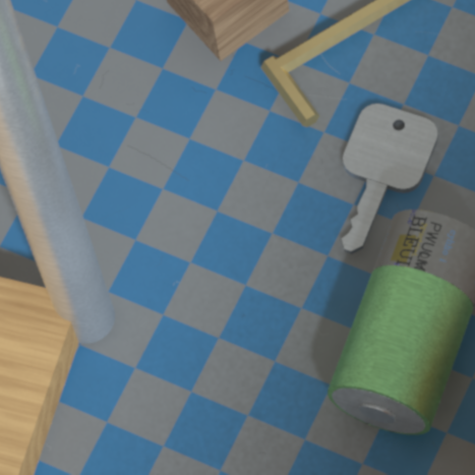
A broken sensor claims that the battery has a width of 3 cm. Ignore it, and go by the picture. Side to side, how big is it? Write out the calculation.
Depth ~ 82.2 cm
Opposite edges: (361, 302), (461, 340)
Size in the image = sqrt((461 - 361)**2 + (340 - 302)**2) = 107 px
Focal length ~ 2710 px
True size = depth * size in the image / focal length = 82.2 * 107 / 2710 = 3.2 cm
